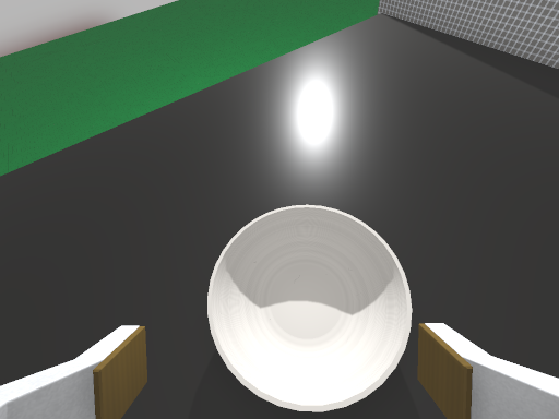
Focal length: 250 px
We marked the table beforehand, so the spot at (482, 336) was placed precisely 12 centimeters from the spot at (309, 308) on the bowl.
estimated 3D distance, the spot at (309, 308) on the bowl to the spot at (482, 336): 12 centimeters
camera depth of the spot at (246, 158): 30 centimeters
